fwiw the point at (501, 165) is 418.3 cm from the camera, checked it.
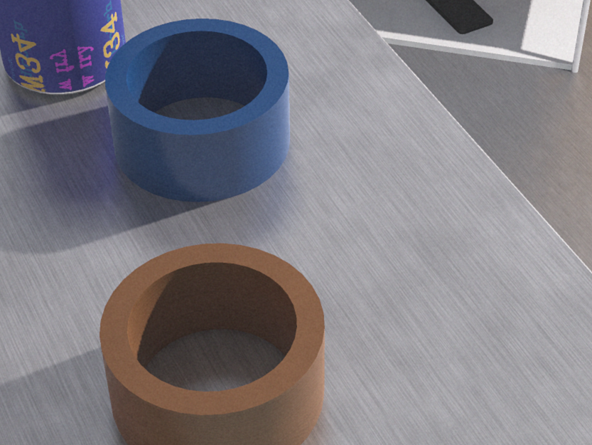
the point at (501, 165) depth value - 418.3 cm.
